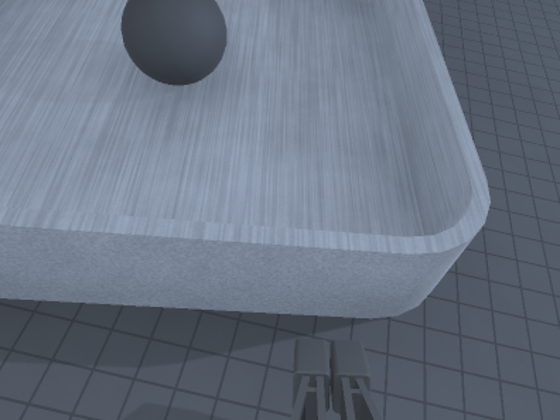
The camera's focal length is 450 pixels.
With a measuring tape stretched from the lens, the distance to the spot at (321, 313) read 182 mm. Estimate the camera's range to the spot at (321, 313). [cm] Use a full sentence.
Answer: The spot at (321, 313) has a depth from the camera of 18.2 centimeters.
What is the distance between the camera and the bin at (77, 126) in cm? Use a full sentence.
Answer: Relative to the camera, the bin at (77, 126) sits at a depth of 22.8 centimeters.
